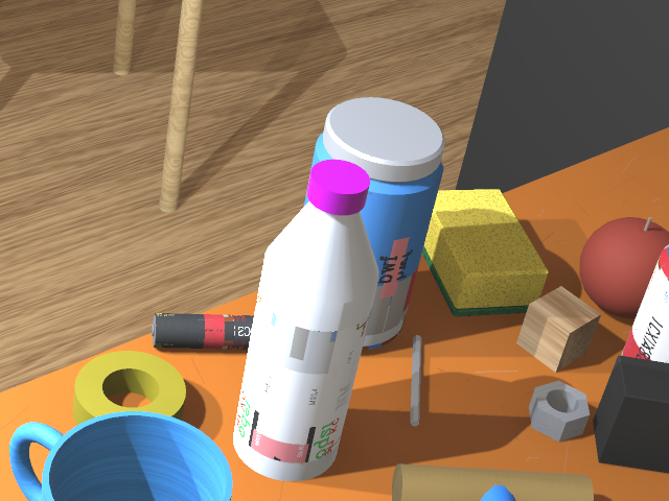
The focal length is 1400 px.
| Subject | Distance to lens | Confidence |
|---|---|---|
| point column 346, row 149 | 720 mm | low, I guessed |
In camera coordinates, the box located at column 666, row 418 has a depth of 811 mm.
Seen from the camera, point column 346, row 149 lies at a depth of 795 mm.
